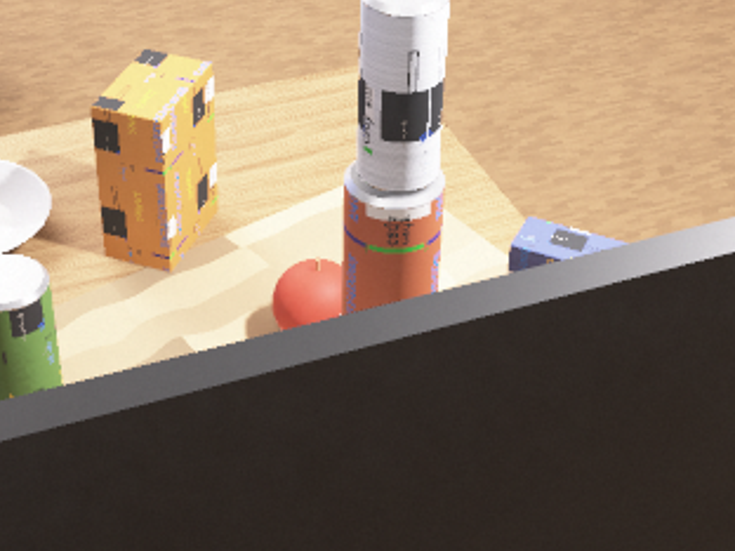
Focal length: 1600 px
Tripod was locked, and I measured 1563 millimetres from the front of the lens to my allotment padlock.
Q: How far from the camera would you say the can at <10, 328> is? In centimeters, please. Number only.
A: 116.7
